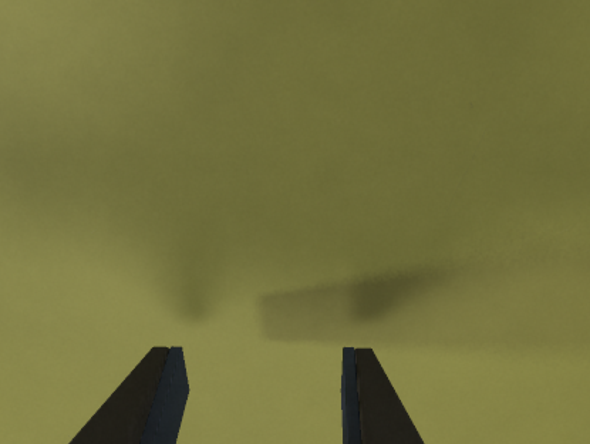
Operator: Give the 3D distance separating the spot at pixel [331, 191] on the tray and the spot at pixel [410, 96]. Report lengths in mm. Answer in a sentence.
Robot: It's about 23 millimetres.
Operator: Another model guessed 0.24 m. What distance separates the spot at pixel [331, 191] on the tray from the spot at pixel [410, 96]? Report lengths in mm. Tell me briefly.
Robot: About 23 millimetres, straight-line.
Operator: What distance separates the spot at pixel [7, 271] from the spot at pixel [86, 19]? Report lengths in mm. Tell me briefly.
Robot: Straight line: 57 millimetres.
